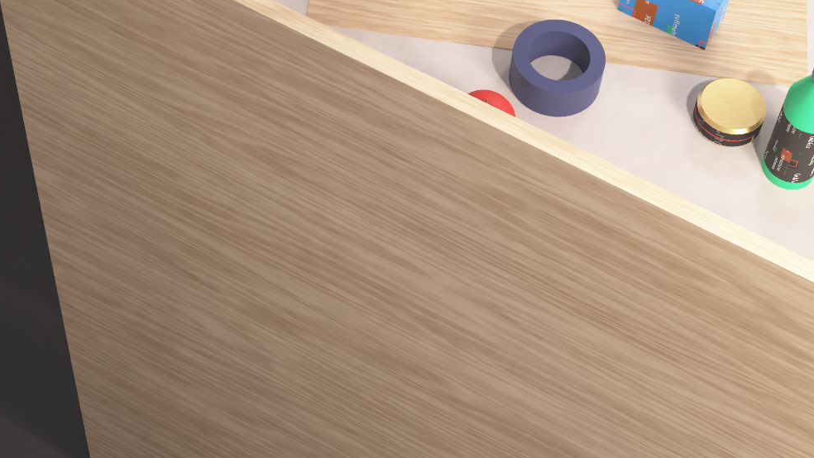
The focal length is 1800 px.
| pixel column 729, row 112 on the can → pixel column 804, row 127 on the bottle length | 14 cm |
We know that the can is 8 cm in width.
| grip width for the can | 8 cm |
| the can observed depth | 211 cm |
